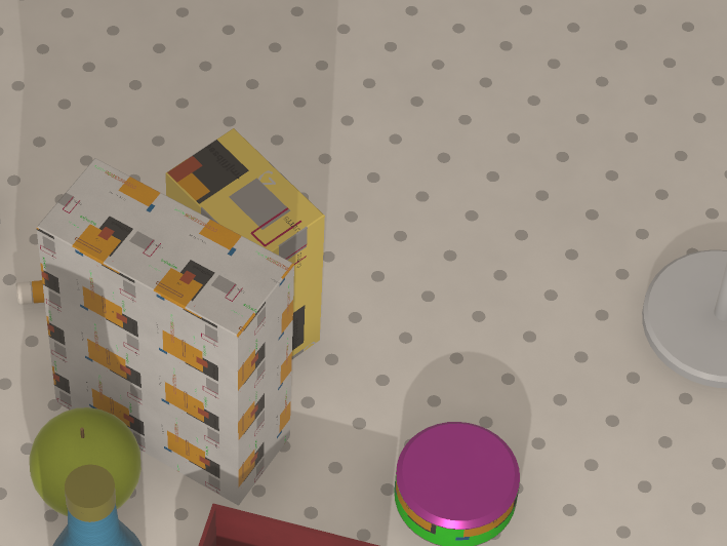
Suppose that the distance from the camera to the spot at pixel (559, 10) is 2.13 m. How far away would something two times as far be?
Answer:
4.26 m
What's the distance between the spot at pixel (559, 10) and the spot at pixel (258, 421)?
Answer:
Approximately 0.49 m
